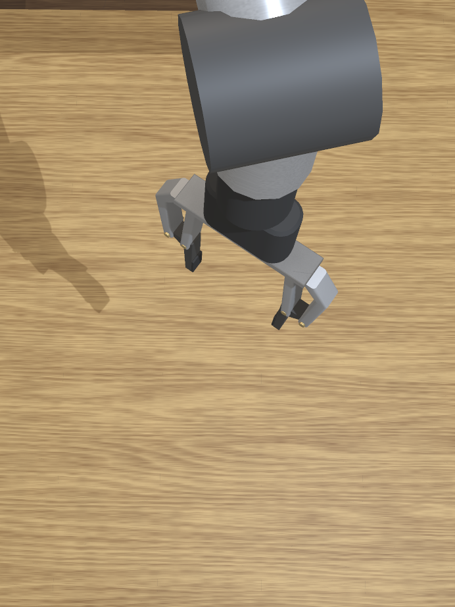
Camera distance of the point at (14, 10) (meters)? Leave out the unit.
1.738

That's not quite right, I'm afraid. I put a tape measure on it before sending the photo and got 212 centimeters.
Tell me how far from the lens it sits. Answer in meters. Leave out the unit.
2.12

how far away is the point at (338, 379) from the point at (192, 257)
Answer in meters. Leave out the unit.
1.184

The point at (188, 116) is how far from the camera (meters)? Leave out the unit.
2.062

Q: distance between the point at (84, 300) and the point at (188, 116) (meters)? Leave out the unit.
0.494

